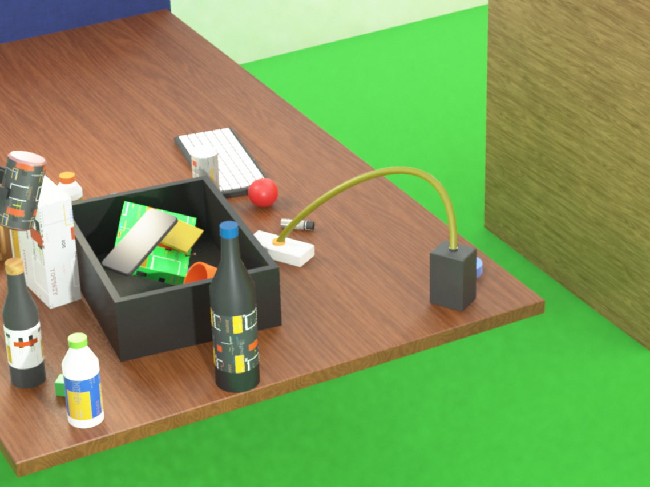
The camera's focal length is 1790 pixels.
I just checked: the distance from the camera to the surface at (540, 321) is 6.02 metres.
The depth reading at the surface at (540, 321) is 6.02 metres.
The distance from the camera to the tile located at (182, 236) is 4.39 metres.
